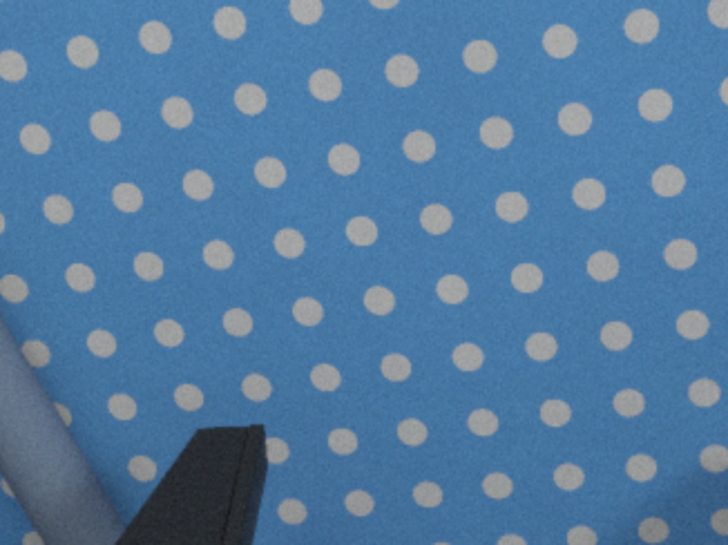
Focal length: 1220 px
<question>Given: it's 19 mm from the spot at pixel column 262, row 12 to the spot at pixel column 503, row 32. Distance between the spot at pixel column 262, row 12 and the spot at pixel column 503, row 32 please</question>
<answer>19 mm</answer>
